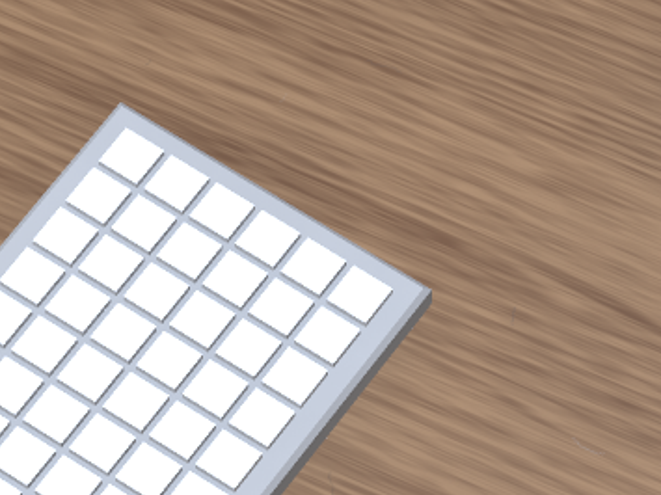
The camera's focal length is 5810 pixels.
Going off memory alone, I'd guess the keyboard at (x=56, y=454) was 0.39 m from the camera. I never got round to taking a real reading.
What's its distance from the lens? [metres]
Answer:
approximately 1.93 m
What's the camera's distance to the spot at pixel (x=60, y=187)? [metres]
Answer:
approximately 1.98 m
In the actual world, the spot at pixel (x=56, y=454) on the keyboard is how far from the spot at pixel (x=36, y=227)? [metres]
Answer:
approximately 0.09 m
